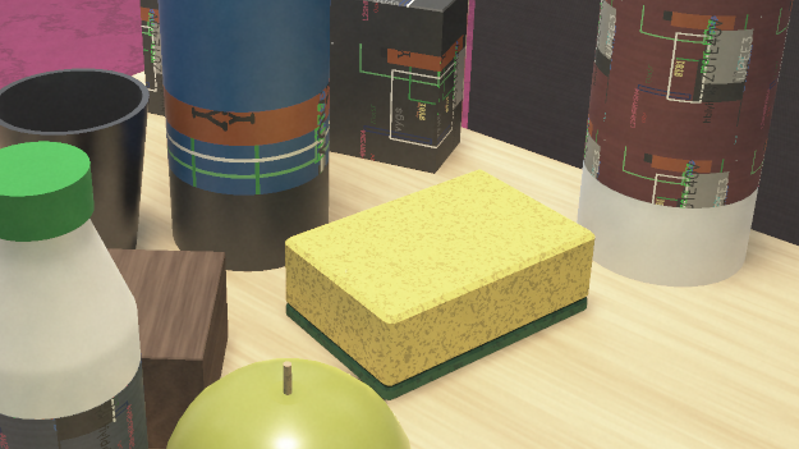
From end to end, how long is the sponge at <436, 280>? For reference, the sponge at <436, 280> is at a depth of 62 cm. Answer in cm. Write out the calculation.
Depth = 62.0 cm (as stated)
Opposite edges: (306, 331), (586, 229)
Span in pixels = √((586 − 306)² + (331 − 229)²) = 298 px
Focal length ≈ 1150 px
Physical span = depth × span in pixels / focal length = 62.0 × 298 / 1150 = 16.1 cm
